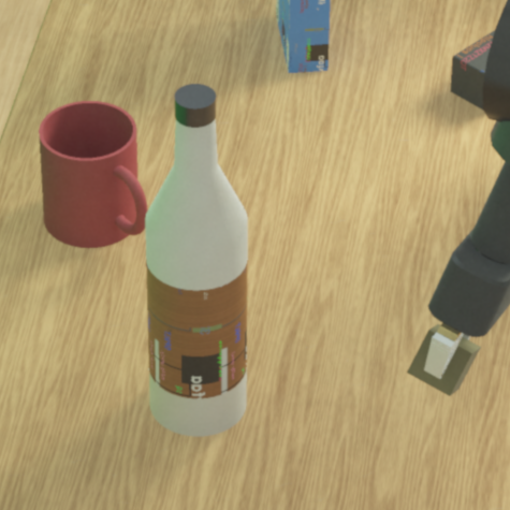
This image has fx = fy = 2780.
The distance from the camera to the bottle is 2.1 meters.
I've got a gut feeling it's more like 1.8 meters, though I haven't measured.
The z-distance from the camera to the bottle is 2.1 meters.
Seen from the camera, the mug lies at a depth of 2.3 meters.
